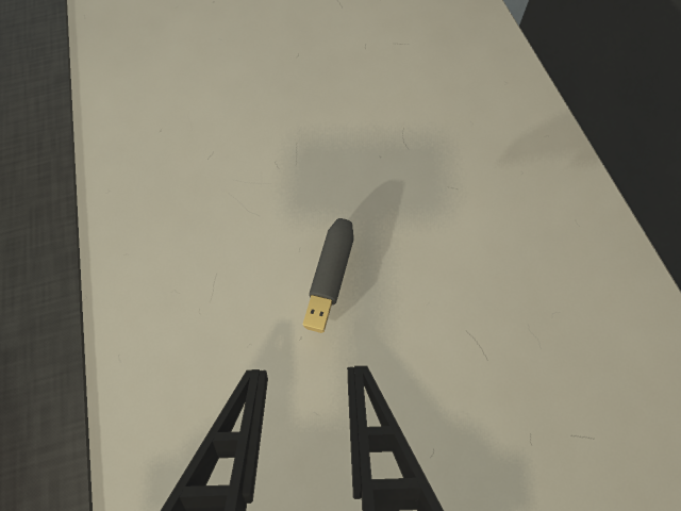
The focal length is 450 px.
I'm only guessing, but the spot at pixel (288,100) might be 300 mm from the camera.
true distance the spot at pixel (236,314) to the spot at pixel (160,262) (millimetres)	42
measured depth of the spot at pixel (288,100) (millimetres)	219
